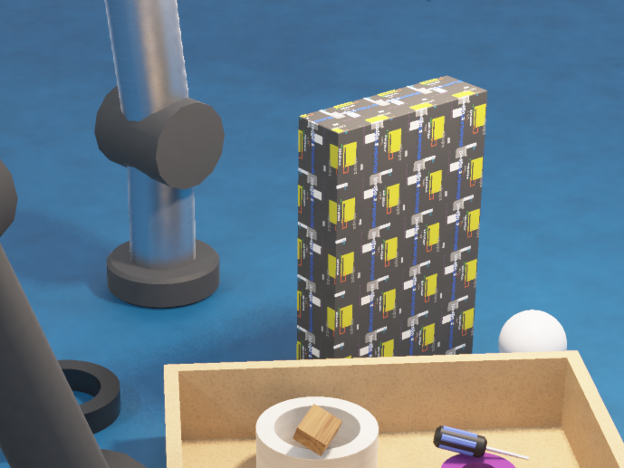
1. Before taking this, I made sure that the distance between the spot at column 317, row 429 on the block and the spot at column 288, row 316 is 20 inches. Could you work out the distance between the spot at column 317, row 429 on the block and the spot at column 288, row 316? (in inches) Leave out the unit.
20
